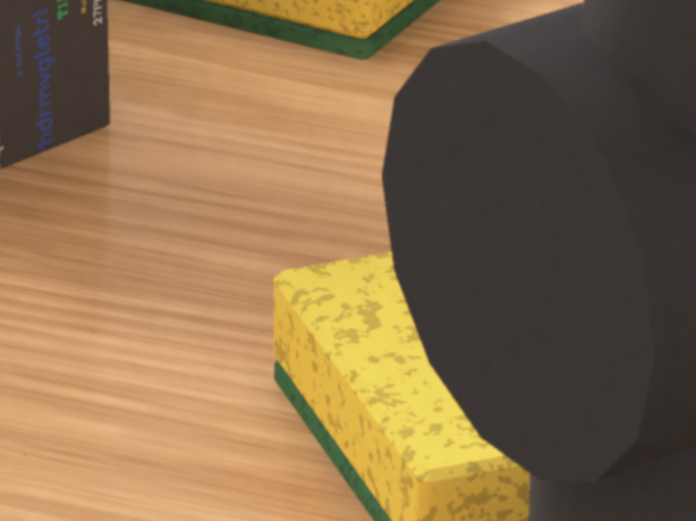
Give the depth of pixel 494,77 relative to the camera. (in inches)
33.3 in
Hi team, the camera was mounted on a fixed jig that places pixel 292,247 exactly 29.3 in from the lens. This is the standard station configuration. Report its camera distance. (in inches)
29.3 in
